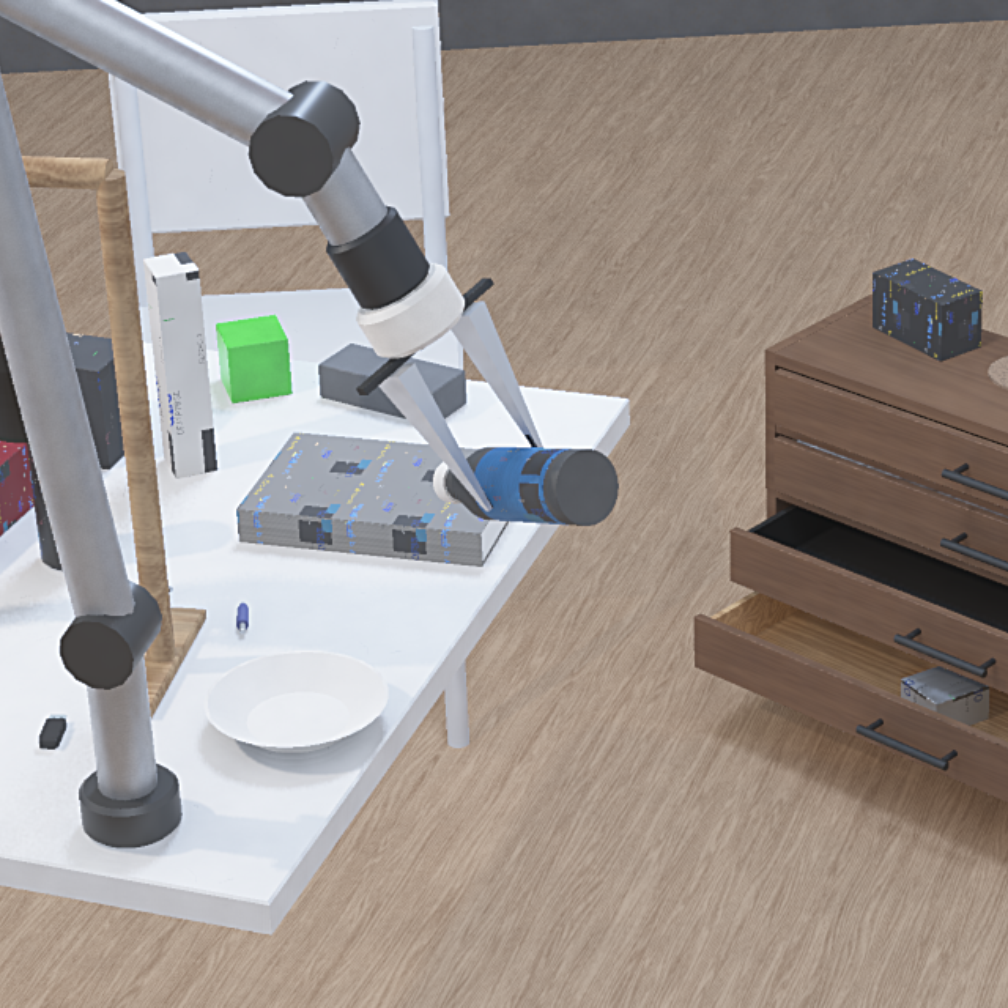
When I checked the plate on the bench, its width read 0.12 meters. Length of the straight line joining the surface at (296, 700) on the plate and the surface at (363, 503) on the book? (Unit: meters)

0.24 m

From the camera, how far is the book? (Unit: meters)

2.37 m

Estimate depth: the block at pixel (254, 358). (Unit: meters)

2.58 m

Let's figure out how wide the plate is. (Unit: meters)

0.12 m

